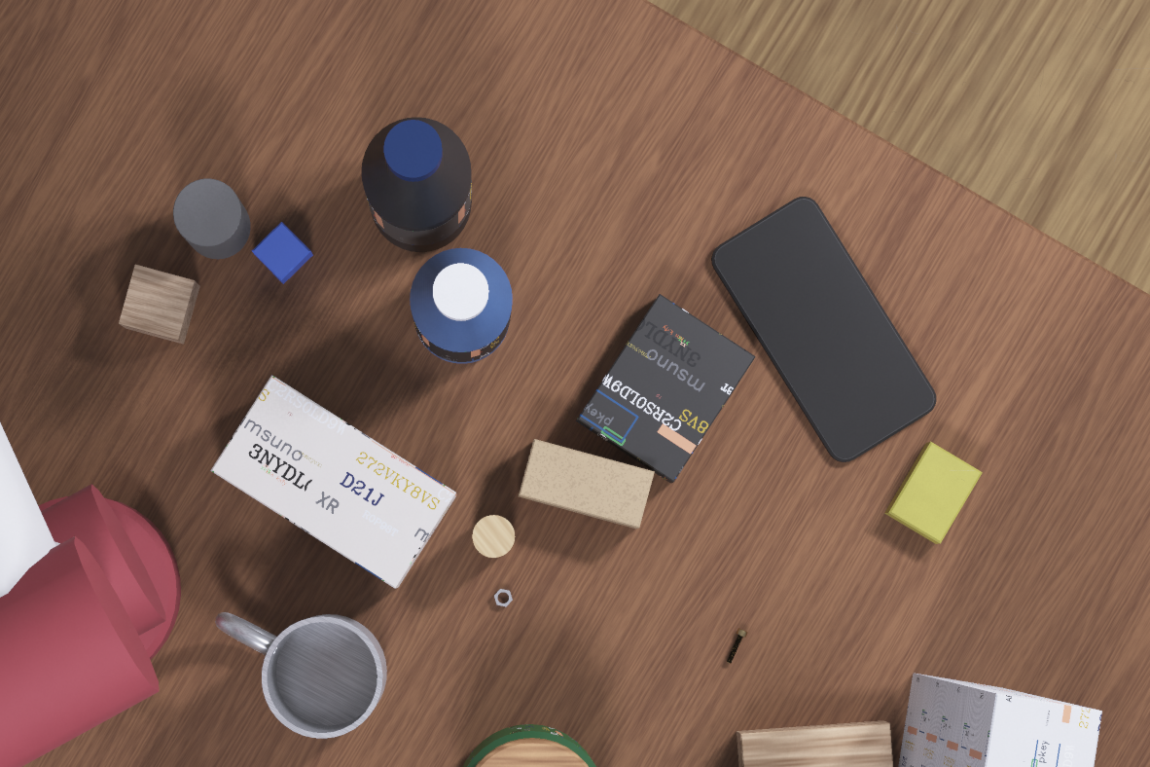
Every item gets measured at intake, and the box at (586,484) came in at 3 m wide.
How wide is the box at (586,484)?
That 3 m doesn't fit this picture. I'd estimate 3 centimetres.
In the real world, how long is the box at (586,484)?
7 centimetres
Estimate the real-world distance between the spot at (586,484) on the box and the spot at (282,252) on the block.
22 centimetres
